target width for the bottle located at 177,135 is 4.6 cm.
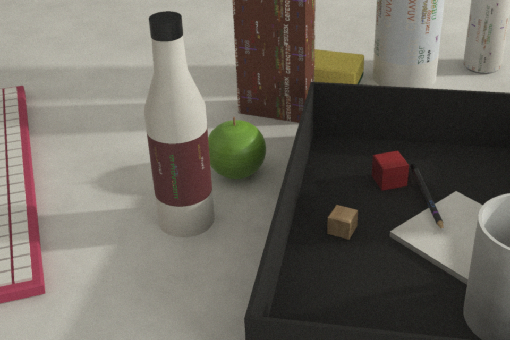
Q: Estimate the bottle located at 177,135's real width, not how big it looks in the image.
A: 5.8 cm.
